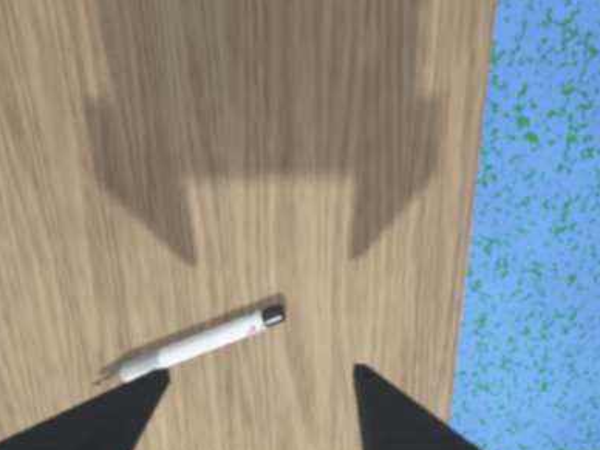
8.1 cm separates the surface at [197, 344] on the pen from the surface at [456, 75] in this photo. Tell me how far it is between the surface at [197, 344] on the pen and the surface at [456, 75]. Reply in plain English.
It comes to 8.1 cm.

